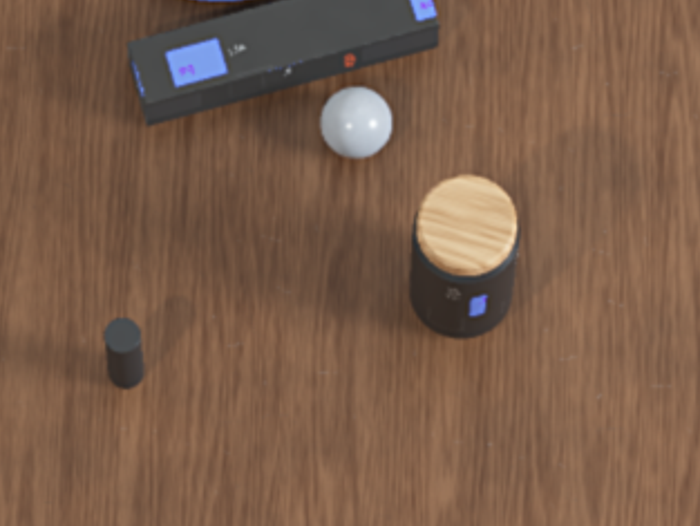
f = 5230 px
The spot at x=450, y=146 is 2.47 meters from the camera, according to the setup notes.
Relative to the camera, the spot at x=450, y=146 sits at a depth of 2.47 meters.
